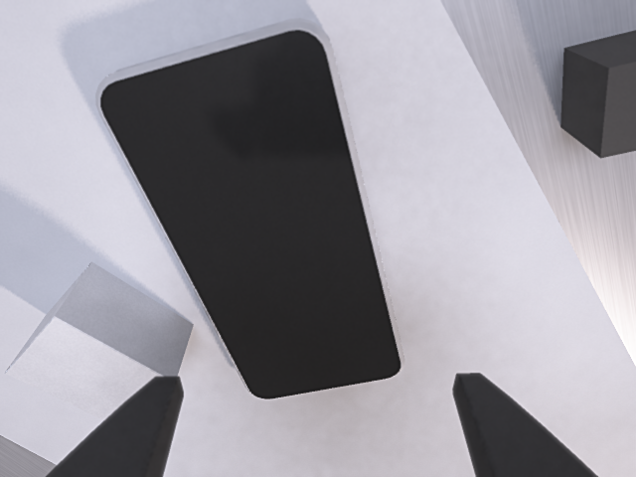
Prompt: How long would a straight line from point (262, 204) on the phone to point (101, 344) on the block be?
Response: 7.4 centimeters

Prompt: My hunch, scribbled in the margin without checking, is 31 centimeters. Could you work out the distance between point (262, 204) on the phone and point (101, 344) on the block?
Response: 7.4 centimeters

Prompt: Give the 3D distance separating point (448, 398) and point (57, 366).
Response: 17.1 centimeters

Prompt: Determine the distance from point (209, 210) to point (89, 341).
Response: 6.1 centimeters

